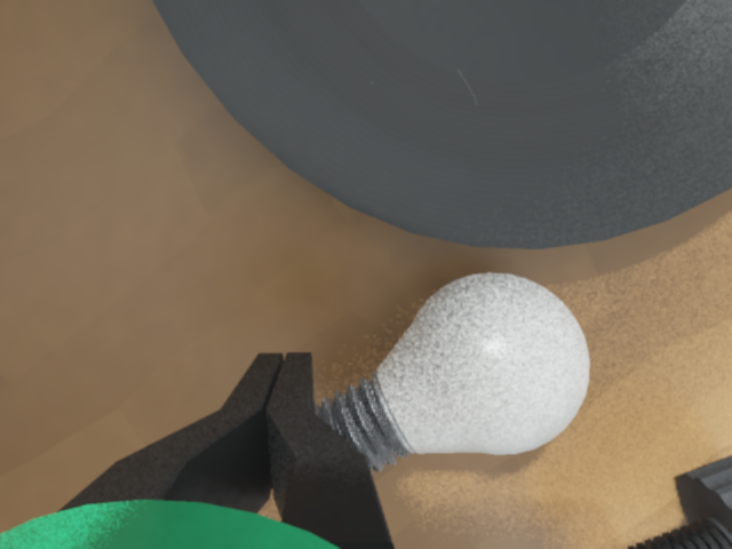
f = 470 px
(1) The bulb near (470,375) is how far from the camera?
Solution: I'd say 11.2 cm.
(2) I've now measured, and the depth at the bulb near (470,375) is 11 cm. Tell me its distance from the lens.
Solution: You said it's 11 cm.
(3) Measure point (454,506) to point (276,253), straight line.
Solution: I get 11.2 cm.
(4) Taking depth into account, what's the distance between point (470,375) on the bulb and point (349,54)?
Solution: I get 8.8 cm.
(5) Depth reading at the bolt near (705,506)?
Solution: That's 15.9 cm.
